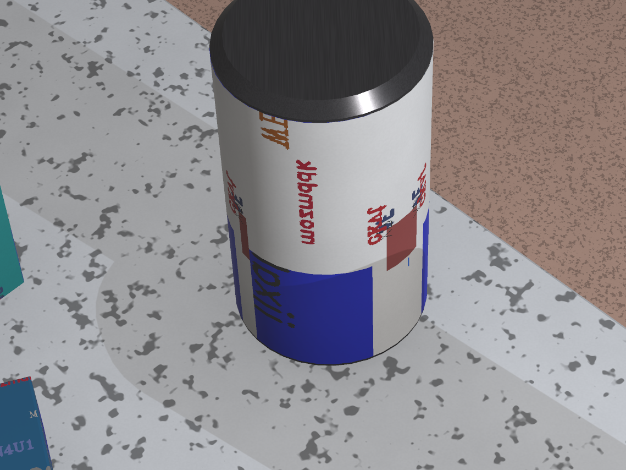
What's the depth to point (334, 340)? About 0.554 meters.
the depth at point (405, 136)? About 0.498 meters.
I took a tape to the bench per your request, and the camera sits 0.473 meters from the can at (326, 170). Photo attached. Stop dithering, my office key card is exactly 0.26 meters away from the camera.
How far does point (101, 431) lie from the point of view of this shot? About 0.531 meters.
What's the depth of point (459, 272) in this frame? About 0.569 meters.
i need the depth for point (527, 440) About 0.523 meters.
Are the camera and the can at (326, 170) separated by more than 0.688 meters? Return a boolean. False
